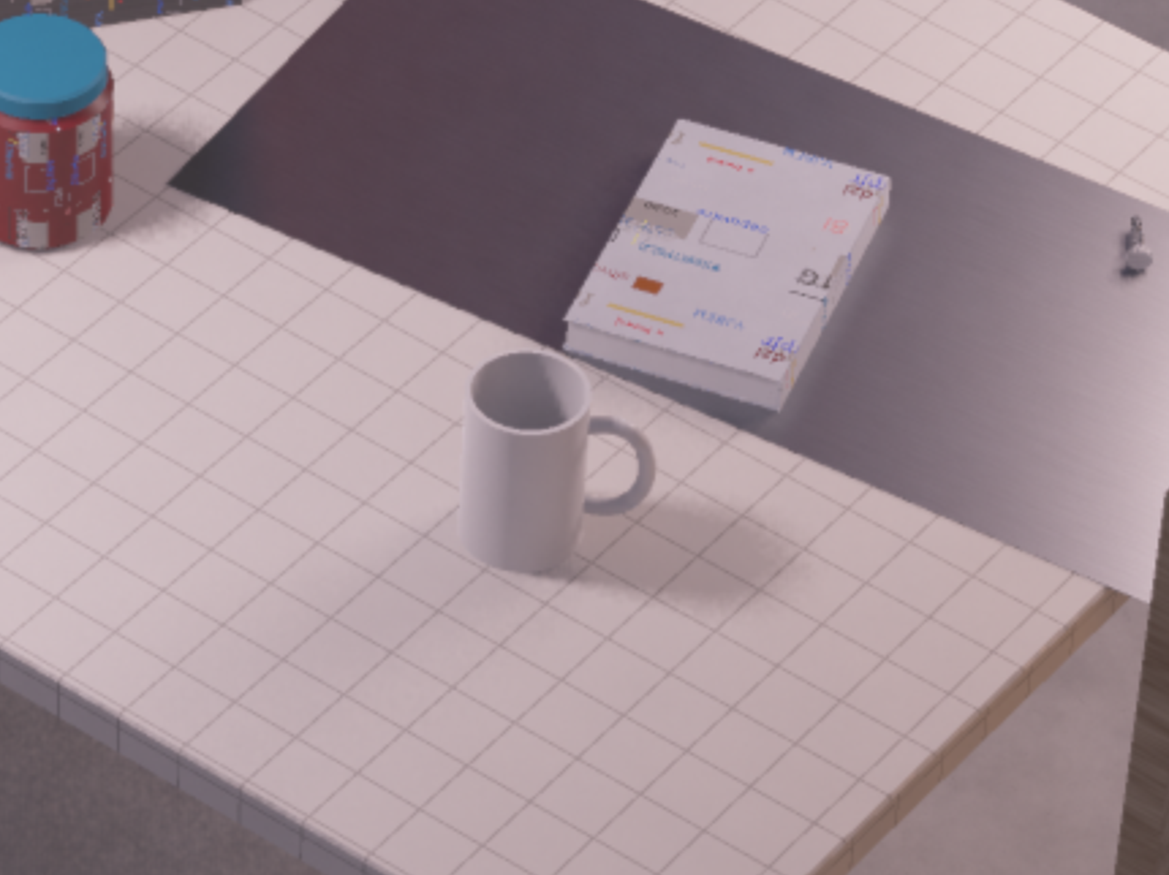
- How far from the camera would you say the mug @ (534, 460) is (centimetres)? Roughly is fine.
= 393
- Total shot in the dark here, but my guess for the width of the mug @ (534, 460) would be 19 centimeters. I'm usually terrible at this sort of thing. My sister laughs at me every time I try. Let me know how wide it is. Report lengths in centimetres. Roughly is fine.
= 10
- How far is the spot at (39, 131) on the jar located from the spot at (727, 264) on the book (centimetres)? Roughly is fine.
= 38
